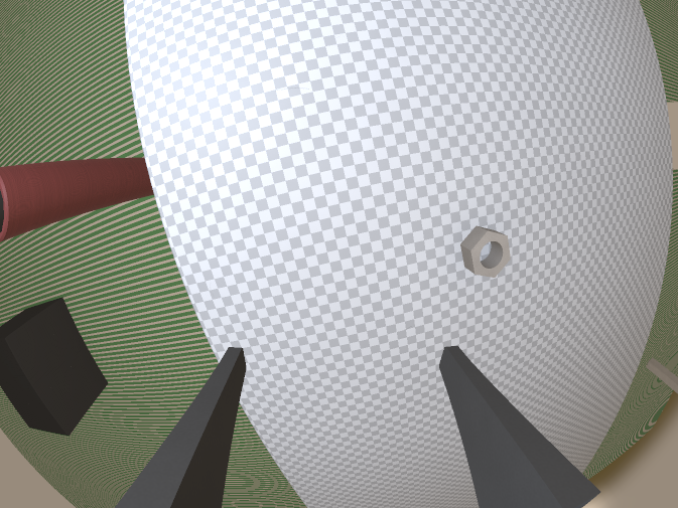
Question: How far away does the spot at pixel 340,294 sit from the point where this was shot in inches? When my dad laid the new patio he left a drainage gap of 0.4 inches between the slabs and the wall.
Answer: 10 inches

